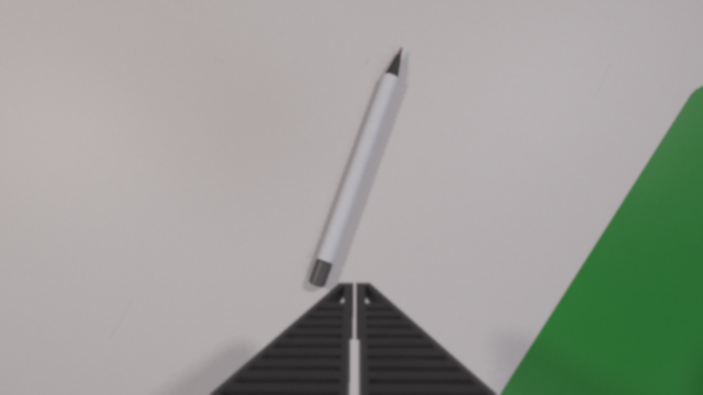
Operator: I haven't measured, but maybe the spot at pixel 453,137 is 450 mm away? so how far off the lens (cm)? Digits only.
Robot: 23
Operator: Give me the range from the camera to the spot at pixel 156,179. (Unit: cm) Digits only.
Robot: 22.2
